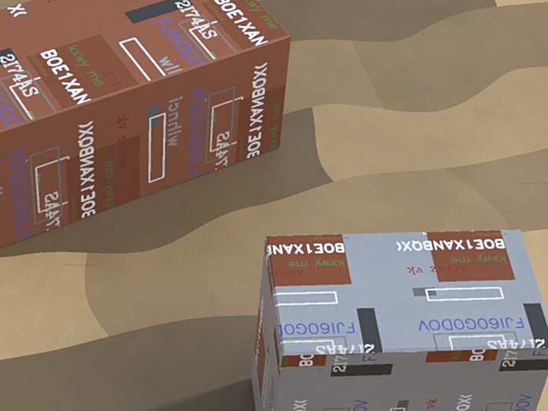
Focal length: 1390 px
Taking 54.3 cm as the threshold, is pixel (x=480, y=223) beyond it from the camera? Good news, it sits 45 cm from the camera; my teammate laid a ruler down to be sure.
No.
